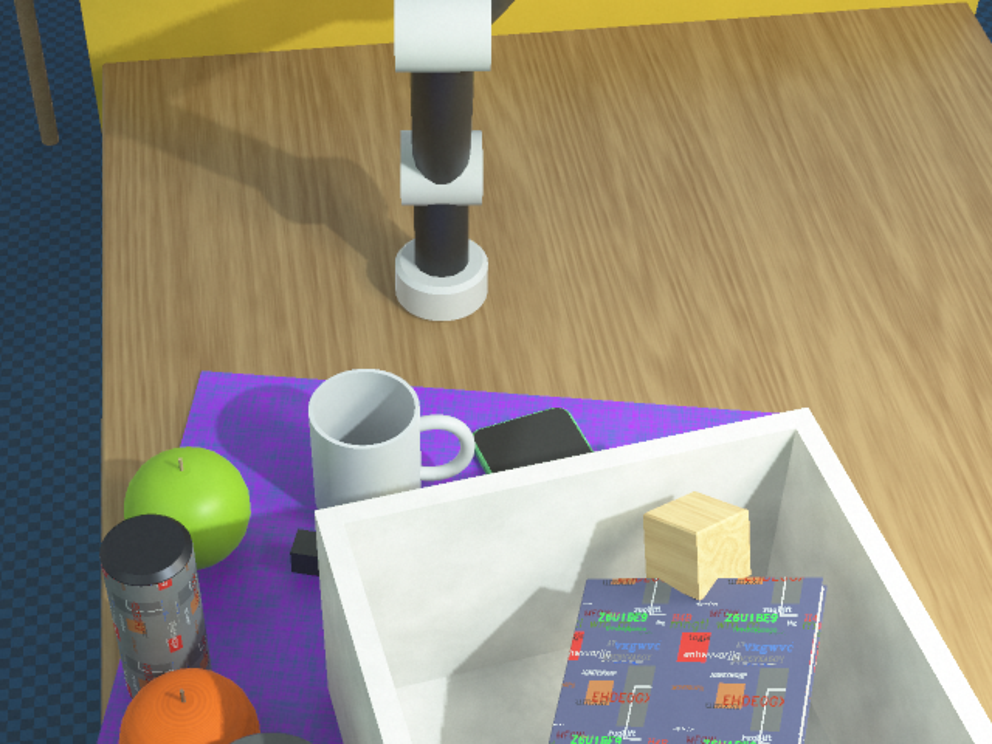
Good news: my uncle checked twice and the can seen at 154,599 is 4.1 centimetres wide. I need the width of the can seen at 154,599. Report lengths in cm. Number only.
4.1
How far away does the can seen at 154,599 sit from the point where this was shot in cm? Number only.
84.3
